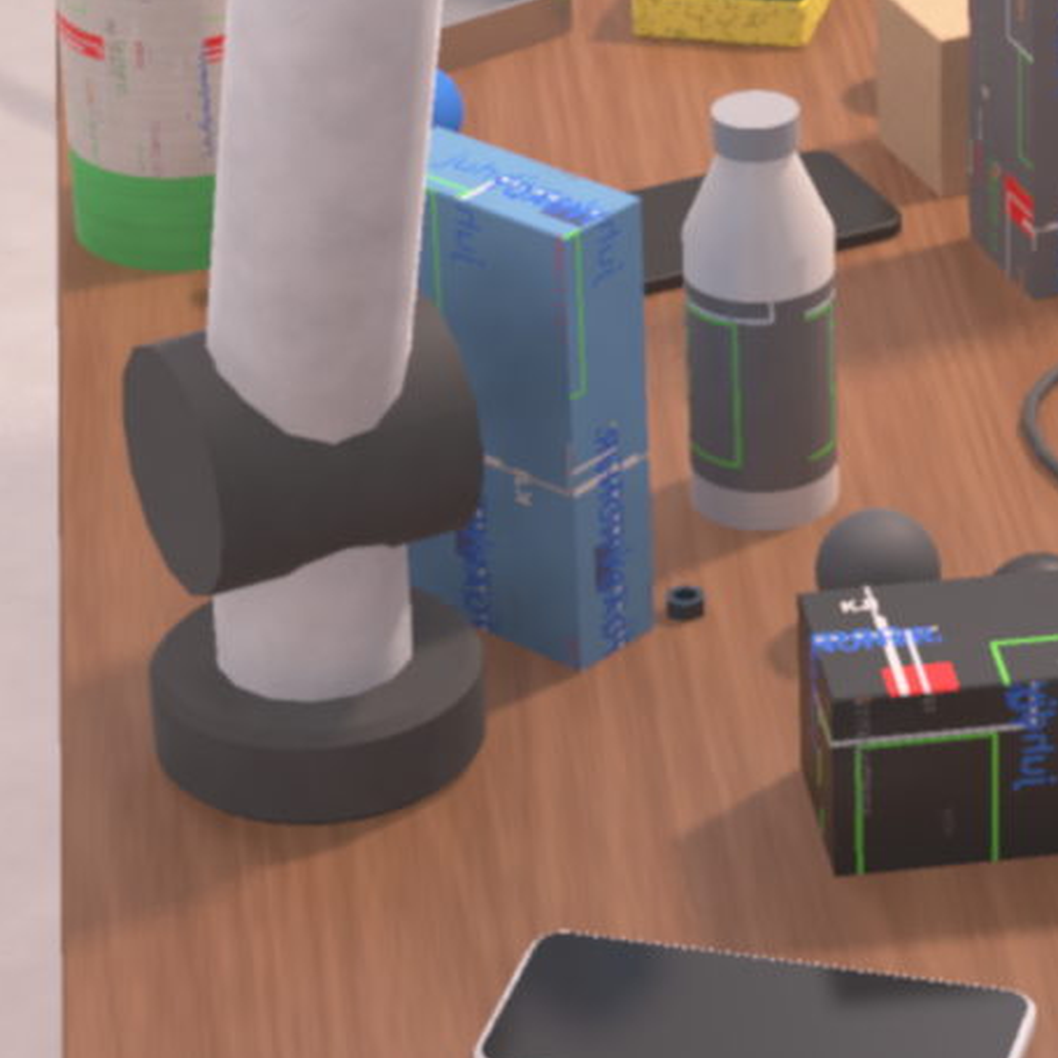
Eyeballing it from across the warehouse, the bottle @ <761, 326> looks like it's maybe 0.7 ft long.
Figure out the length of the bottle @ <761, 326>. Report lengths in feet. About 0.5 ft
